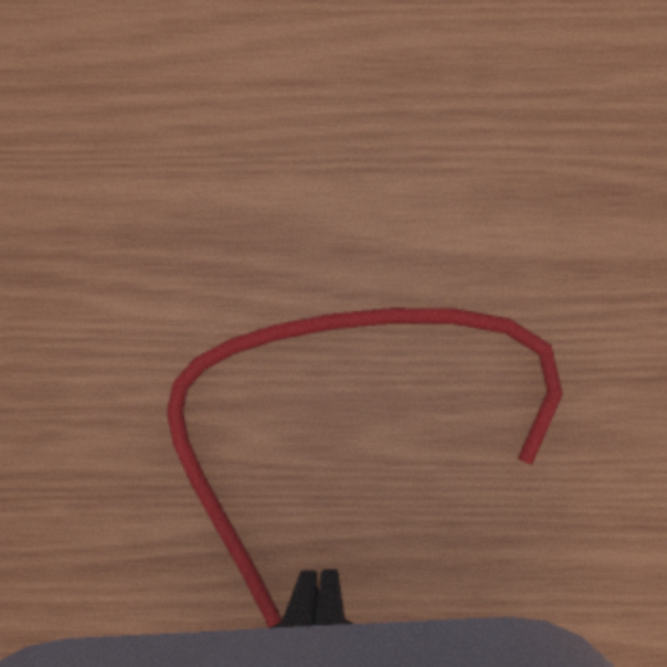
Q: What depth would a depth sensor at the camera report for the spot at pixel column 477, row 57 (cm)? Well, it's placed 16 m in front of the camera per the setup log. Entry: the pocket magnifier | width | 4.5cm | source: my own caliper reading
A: About 16.5cm, going by the photo. Is 16 m a typo?
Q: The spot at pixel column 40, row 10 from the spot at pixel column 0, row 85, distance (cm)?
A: Straight line: 2cm.
